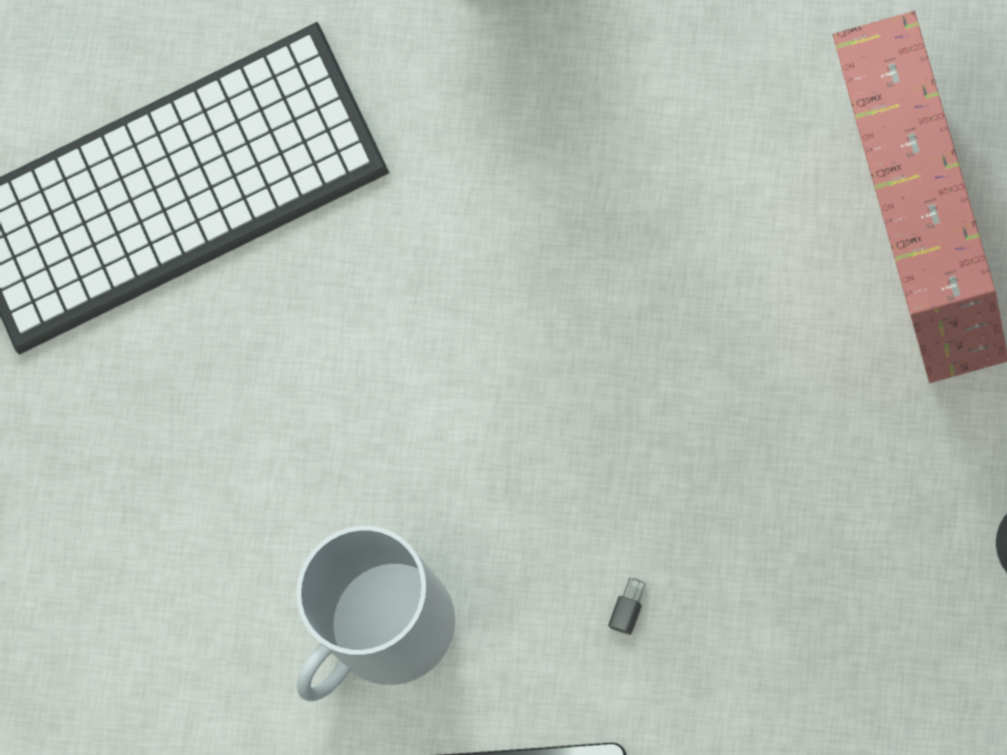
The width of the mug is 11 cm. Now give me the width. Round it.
11 cm
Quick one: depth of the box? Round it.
about 259 cm
